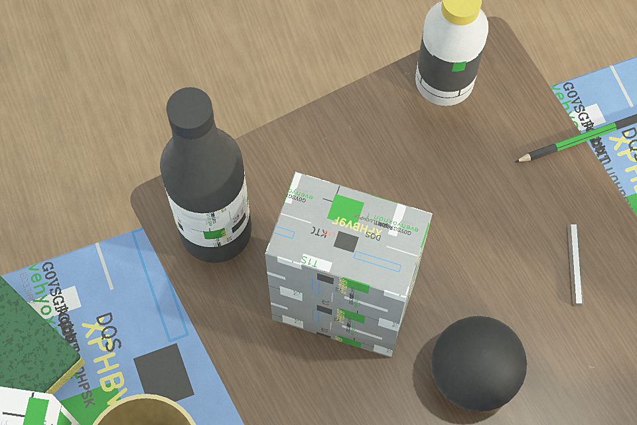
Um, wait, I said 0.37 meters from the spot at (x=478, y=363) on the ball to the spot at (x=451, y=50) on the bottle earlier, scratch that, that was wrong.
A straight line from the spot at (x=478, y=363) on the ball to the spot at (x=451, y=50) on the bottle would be 0.25 meters long.
